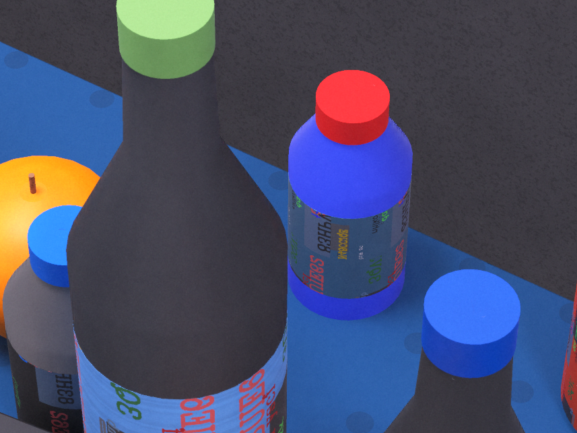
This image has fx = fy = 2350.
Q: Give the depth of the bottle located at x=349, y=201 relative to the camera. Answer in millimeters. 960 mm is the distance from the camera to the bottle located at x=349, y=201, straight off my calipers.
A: 960 mm.
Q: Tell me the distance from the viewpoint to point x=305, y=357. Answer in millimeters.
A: Approximately 1006 mm.
